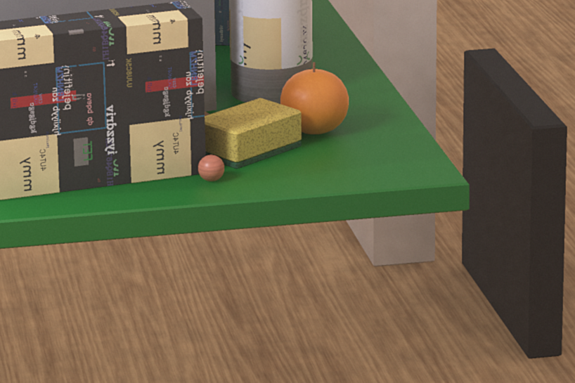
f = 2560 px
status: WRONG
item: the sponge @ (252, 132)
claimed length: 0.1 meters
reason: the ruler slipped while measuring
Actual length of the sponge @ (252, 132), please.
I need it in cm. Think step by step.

Distance ≈ 256.7 cm
Endpoints: (205, 147), (300, 116)
Apparent size = √((300 − 205)² + (147 − 116)²) = 100 px
Real size = distance × apparent size ÷ focal length = 256.7 × 100 ÷ 2560 = 10.0 cm
